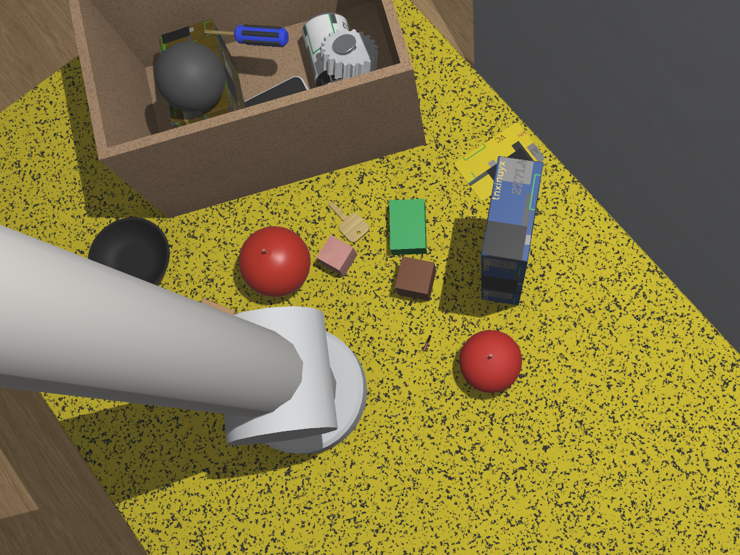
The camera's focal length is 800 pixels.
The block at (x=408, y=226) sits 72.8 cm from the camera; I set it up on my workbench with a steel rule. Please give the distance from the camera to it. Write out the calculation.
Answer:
Depth = 72.8 cm (as stated)
Answer: 72.8 cm
